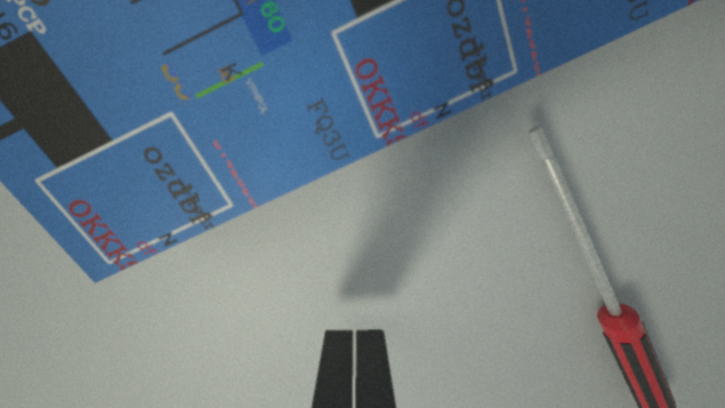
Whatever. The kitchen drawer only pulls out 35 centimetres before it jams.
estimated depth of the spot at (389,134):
6.3 centimetres
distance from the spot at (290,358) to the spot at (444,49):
11.6 centimetres
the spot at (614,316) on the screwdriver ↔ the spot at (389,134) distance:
11.7 centimetres
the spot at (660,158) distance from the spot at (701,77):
2.6 centimetres
